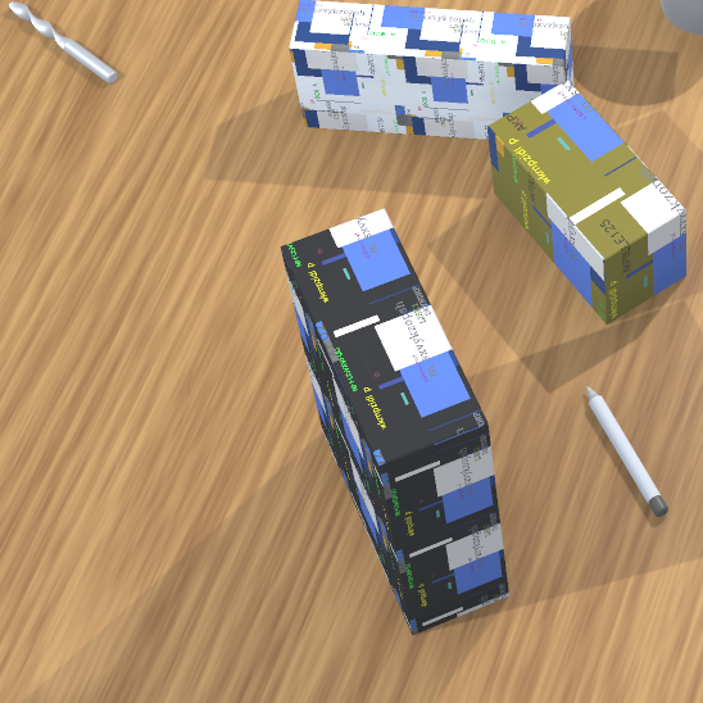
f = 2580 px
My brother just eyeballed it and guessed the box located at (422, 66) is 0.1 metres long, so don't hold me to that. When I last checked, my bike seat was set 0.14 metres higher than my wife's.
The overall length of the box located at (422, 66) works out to 0.18 metres.
